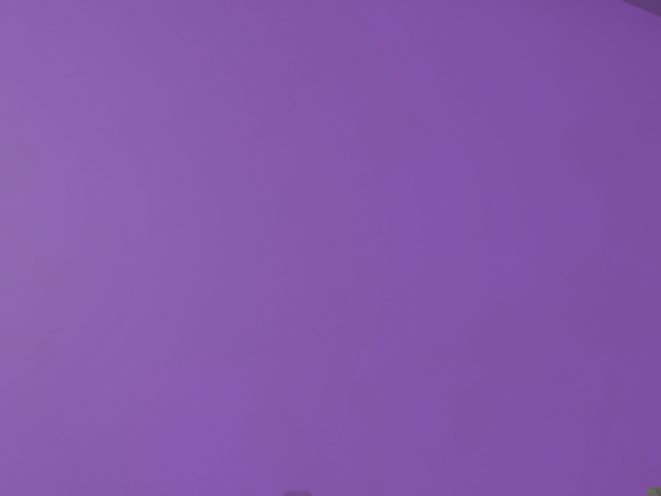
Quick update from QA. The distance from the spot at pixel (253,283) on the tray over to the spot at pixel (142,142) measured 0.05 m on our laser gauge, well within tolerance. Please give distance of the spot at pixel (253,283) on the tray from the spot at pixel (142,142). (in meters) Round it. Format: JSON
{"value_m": 0.05}
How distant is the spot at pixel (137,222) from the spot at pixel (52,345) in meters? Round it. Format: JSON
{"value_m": 0.04}
